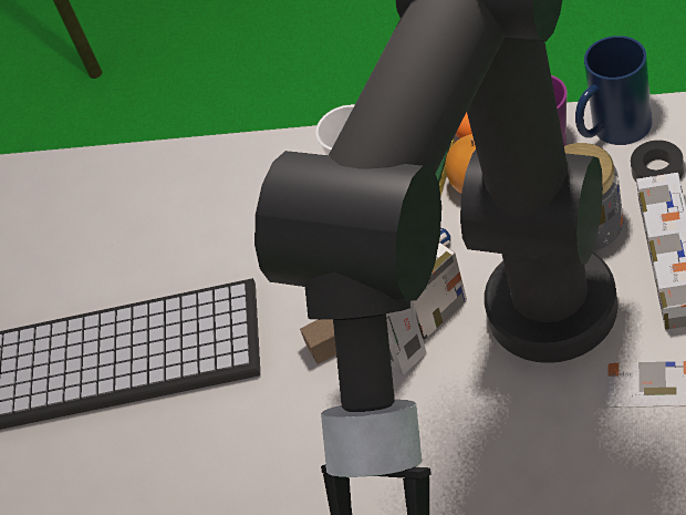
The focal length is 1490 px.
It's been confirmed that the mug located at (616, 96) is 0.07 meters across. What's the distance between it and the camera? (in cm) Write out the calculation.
Real size ~ 7.0 cm (your figure)
Opposite edges: (585, 90), (648, 90)
Size in pixels = 648 - 585 = 63 px
Depth = focal length * real size / size in pixels = 1490 * 7.0 / 63 = 165.6 cm
